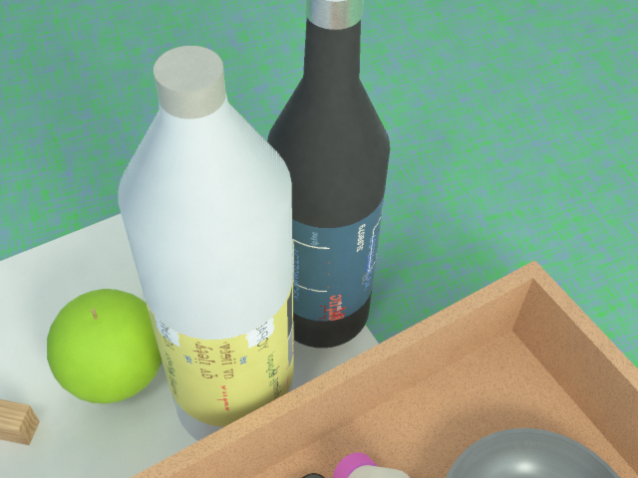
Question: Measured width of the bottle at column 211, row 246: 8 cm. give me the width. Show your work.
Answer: Actual span ≈ 8.0 cm (from the question)
No estimate is needed, so the answer is 8.0 cm.
